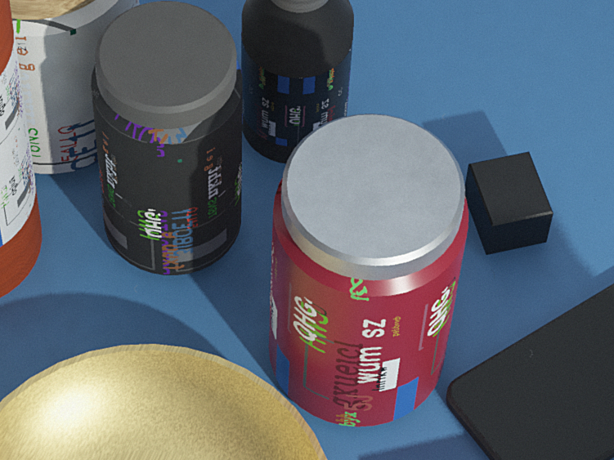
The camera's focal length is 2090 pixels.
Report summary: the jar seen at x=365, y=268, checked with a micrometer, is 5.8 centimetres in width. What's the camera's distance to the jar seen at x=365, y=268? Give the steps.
Real span ≈ 5.8 cm (given)
Endpoints: (272, 267), (459, 273)
Span in pixels = sqrt((459 - 272)^2 + (273 - 267)^2) = 187 px
Distance from the camera = focal length * real span / span in pixels = 2090 * 5.8 / 187 = 64.8 cm
